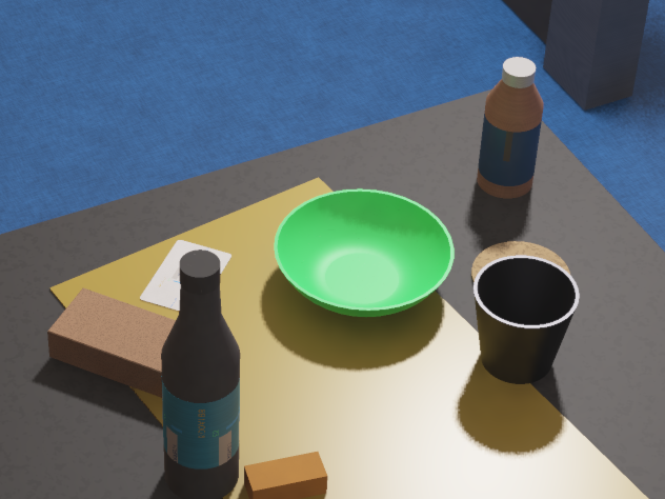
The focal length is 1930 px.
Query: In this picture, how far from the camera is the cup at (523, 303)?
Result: Maybe 5.5 feet.
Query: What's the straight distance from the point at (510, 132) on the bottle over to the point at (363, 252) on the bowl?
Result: Approximately 0.6 feet.
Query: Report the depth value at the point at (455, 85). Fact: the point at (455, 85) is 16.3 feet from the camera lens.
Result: Depth: 16.3 feet.
